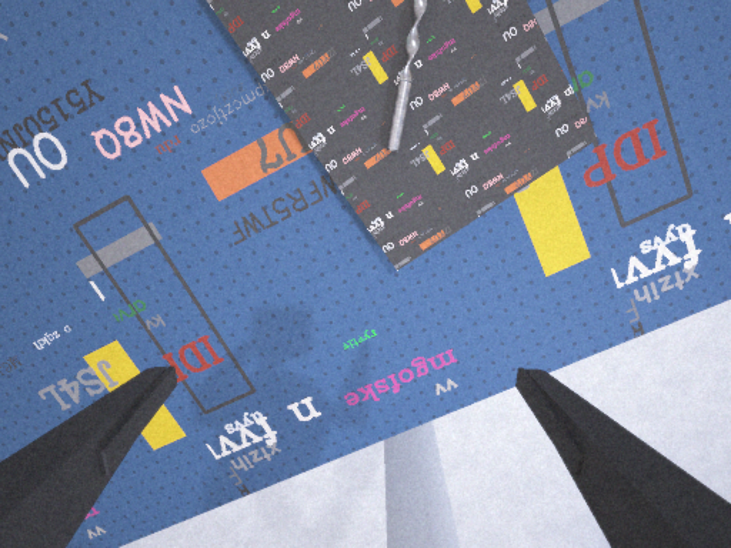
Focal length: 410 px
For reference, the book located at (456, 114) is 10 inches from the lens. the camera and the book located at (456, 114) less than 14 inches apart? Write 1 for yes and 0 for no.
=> 1
